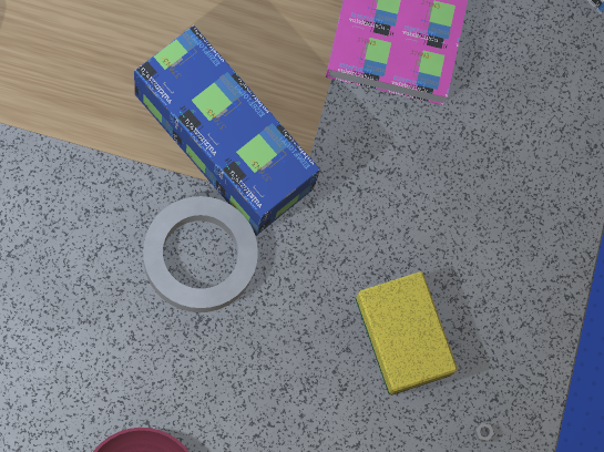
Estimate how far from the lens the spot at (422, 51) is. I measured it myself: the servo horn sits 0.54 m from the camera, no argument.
1.76 m
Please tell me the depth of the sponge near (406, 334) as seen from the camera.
1.68 m
